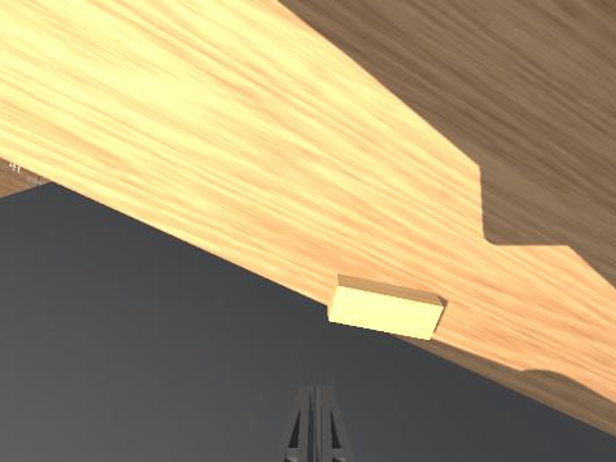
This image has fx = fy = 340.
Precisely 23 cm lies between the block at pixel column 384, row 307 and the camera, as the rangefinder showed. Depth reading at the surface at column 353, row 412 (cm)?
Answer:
72.6
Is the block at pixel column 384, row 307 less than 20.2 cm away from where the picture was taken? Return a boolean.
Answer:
false
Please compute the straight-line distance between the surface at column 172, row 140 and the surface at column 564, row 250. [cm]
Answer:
27.2
